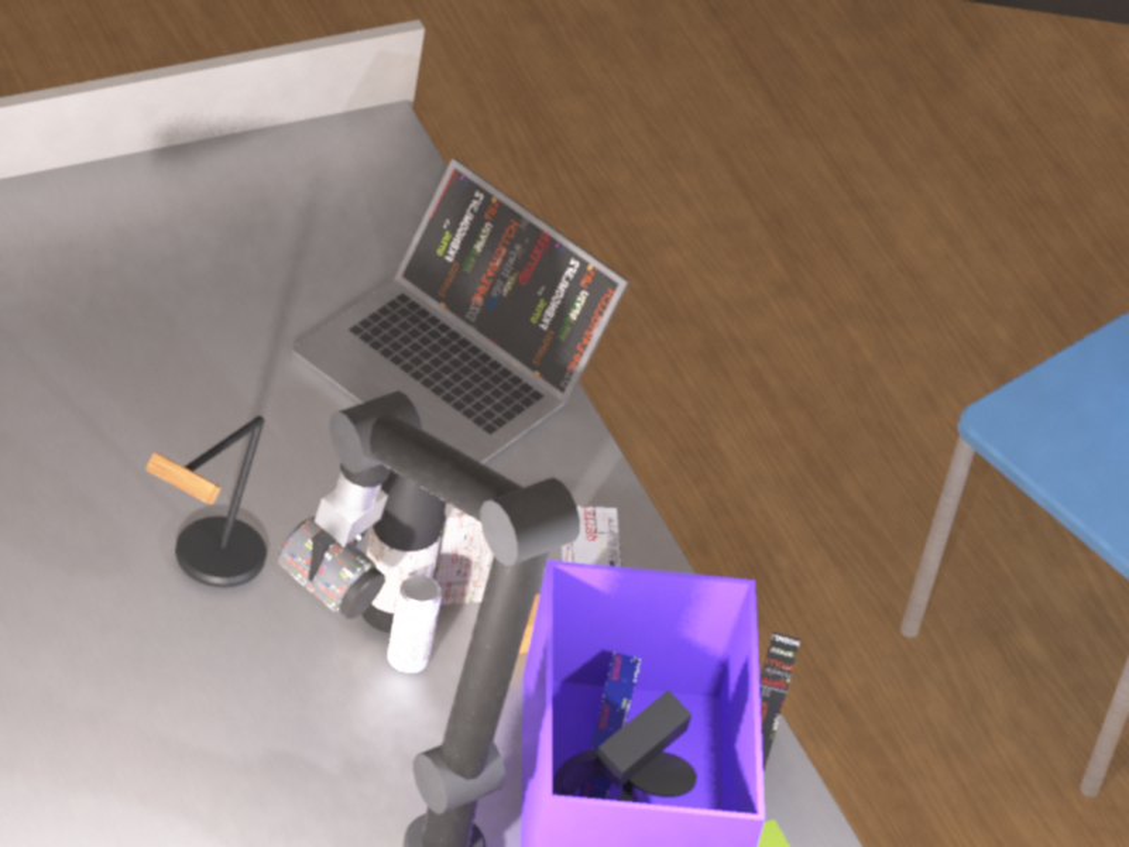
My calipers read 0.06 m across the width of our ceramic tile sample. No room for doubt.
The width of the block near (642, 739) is 0.05 m.
